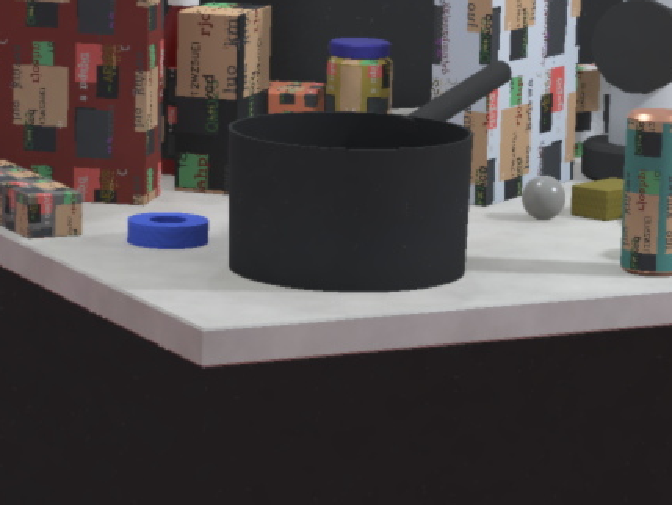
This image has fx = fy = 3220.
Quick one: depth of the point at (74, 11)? Roughly 2.88 m.
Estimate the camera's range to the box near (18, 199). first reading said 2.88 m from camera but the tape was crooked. Maybe 2.75 m.
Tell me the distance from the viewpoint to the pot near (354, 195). Close to 2.53 m.
